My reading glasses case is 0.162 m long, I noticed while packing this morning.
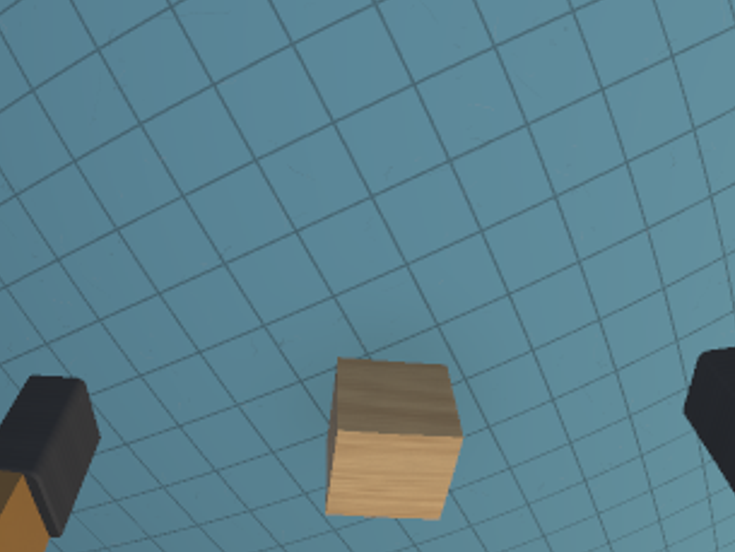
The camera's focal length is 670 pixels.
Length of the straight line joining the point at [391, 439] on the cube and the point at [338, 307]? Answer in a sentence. Between the point at [391, 439] on the cube and the point at [338, 307], the distance is 0.053 m.
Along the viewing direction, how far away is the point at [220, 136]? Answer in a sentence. The point at [220, 136] is at a depth of 0.214 m.
